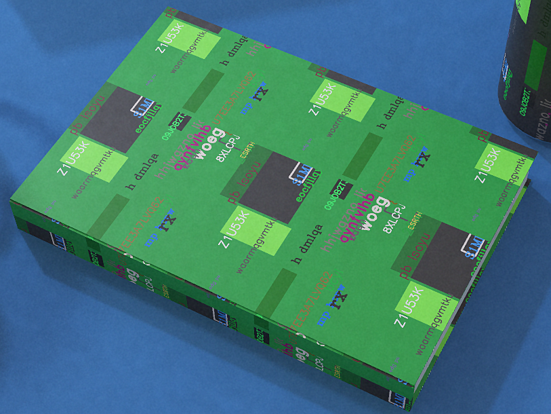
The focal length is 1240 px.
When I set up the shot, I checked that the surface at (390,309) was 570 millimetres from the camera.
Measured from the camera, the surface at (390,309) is 570 millimetres away.
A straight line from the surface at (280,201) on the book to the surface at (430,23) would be 168 millimetres long.
